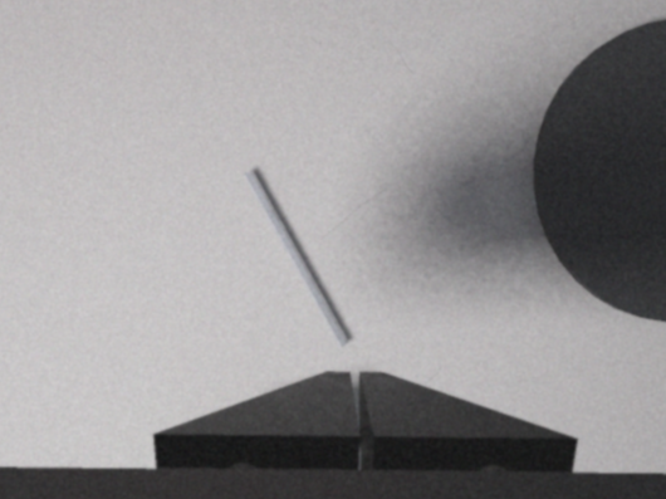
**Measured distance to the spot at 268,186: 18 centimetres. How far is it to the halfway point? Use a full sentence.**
It works out to 9 centimetres.

